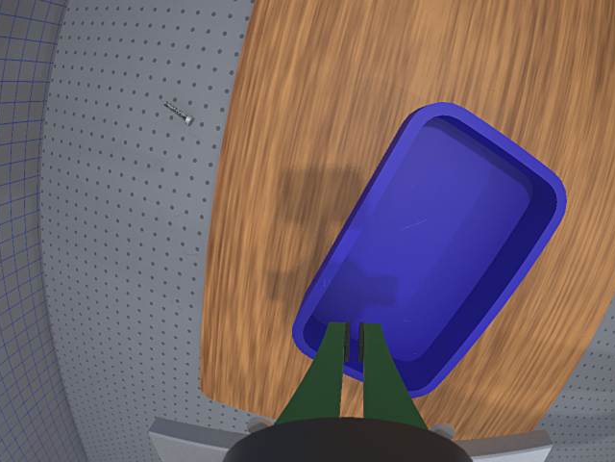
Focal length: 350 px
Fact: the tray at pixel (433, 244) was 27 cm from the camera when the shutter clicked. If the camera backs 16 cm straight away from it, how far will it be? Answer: That would be 43 cm.
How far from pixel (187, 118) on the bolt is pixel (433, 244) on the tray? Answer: It comes to 22.6 cm.
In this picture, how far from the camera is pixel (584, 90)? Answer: The camera is 21.2 cm from pixel (584, 90).
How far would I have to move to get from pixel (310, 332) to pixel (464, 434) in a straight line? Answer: Straight line: 23.2 cm.
